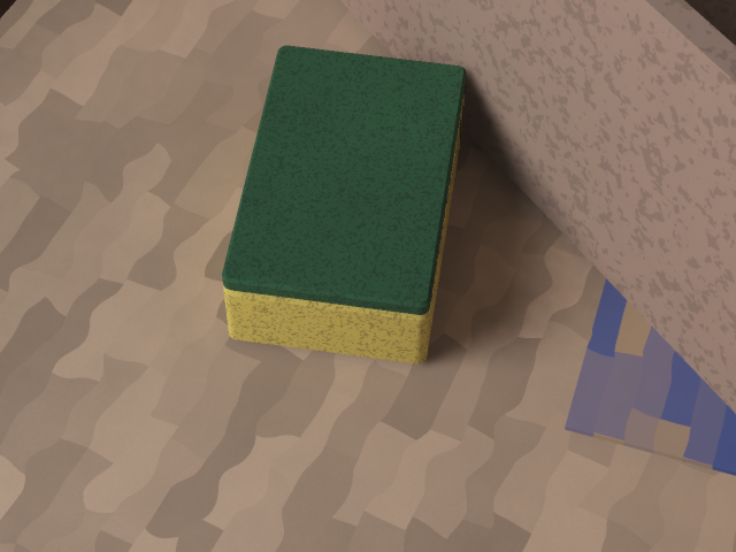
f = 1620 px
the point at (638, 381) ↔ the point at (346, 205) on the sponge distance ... 10.5 centimeters
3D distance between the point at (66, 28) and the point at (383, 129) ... 14.1 centimeters
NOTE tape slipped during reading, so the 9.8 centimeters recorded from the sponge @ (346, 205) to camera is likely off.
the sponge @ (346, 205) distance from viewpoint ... 49.9 centimeters
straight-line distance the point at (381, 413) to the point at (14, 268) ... 13 centimeters
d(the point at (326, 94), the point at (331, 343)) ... 8.2 centimeters
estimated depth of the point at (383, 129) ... 51.6 centimeters
